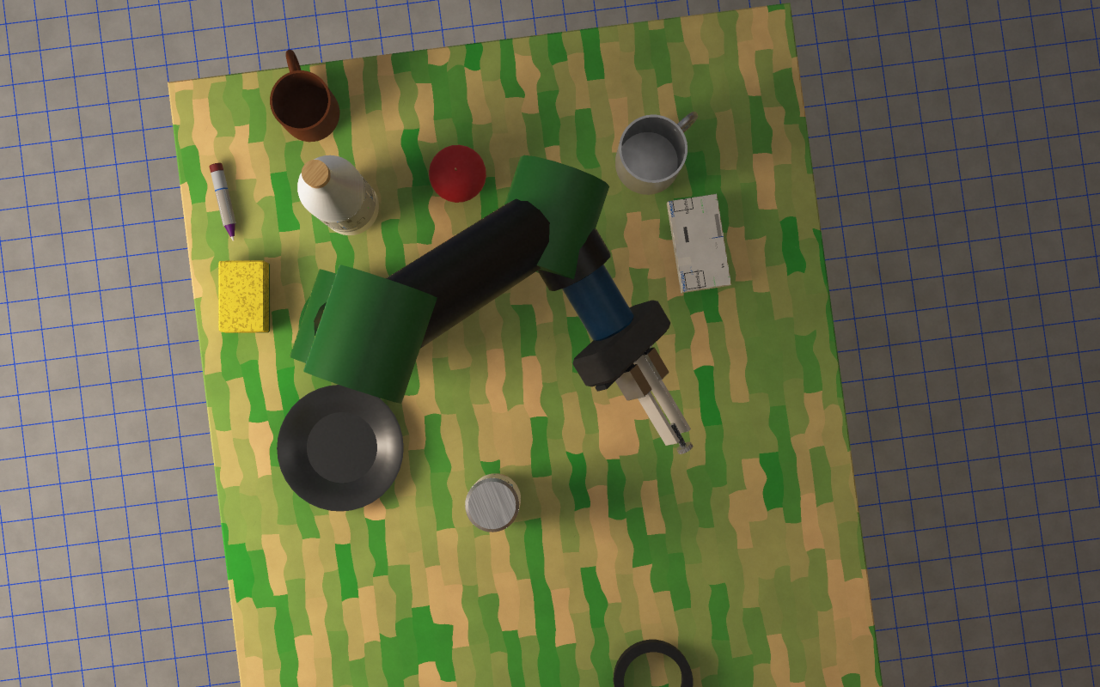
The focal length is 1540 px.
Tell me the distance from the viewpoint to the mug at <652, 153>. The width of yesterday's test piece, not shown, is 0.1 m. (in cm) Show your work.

Physical size: about 8.8 cm
Edges: (621, 139), (685, 157)
Apparent size = sqrt((685 - 621)^2 + (157 - 139)^2) = 66 px
Distance from the camera = focal length * physical size / apparent size = 1540 * 8.8 / 66 = 205.3 cm
